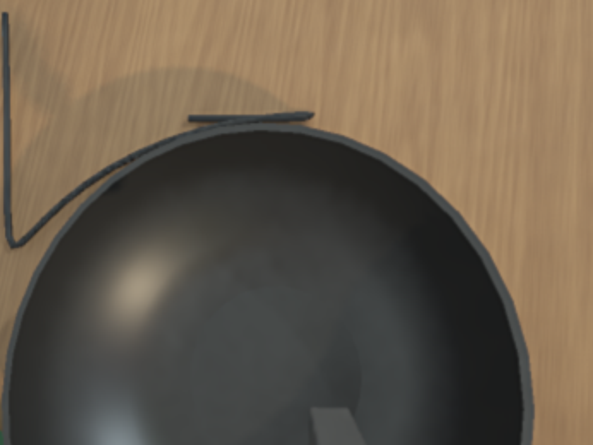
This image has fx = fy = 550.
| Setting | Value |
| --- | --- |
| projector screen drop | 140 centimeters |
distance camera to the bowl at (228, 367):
24.7 centimeters
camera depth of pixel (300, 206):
23.9 centimeters
